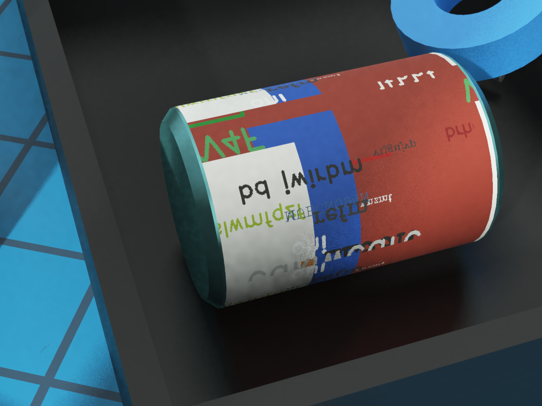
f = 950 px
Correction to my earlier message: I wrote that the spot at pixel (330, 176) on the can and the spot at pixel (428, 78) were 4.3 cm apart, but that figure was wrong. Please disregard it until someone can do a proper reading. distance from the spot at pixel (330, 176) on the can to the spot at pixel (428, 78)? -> 5.4 cm
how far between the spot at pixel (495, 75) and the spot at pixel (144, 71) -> 17.5 cm
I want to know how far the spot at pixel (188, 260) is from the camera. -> 35.6 cm
